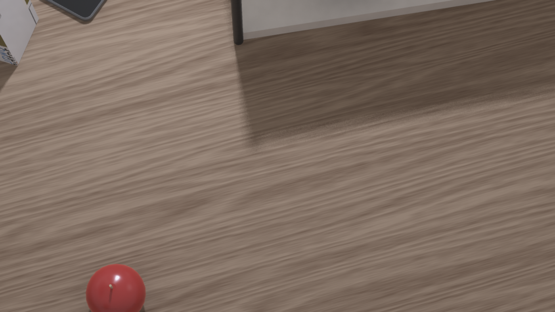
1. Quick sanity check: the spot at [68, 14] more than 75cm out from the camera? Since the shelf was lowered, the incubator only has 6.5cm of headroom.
yep
